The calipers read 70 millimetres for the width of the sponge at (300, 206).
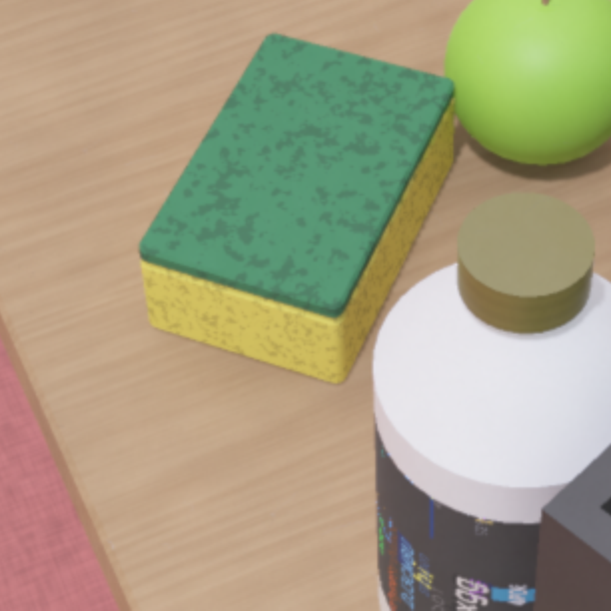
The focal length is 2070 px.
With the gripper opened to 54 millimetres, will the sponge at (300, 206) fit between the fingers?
No
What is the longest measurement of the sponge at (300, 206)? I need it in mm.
Roughly 102 millimetres
